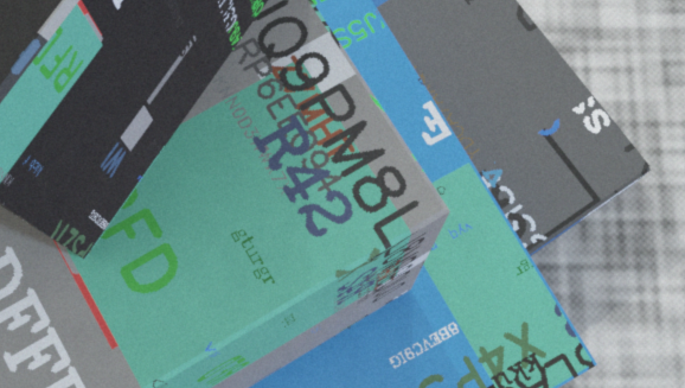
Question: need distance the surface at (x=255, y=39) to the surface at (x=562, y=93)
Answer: 13.5 centimetres

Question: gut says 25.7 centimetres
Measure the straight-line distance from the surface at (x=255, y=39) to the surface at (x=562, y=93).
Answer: 13.5 centimetres

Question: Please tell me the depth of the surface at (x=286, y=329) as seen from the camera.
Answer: 15.3 centimetres

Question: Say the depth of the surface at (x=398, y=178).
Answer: 13.8 centimetres

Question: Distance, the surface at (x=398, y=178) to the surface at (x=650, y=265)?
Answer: 14.4 centimetres

